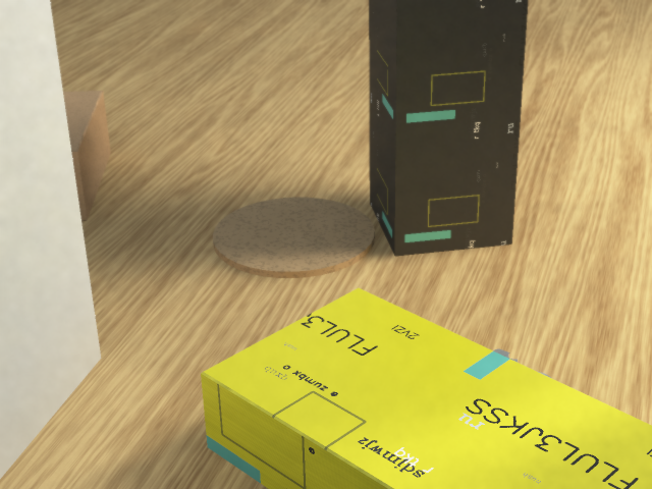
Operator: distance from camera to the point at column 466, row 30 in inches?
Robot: 21.3
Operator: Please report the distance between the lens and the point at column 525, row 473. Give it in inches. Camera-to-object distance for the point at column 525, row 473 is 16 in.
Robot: 16
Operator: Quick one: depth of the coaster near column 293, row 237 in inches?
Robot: 26
